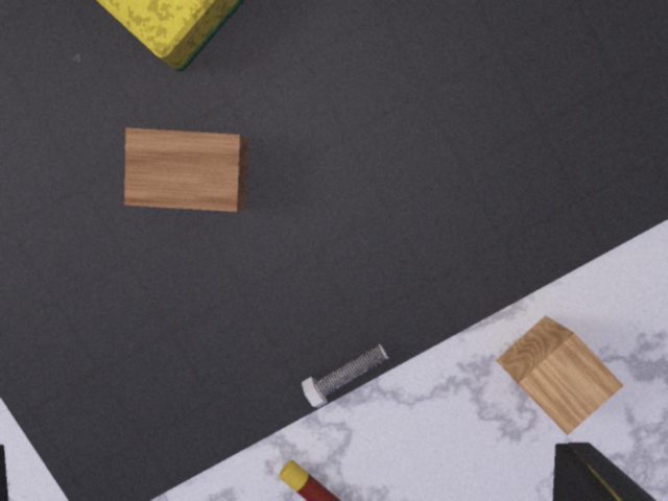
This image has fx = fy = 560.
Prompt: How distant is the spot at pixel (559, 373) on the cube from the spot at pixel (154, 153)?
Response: Roughly 19.1 cm.

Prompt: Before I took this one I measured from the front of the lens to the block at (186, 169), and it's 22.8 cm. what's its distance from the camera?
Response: 22.8 cm from the camera.

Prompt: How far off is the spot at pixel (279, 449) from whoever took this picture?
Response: The camera is 27.1 cm from the spot at pixel (279, 449).

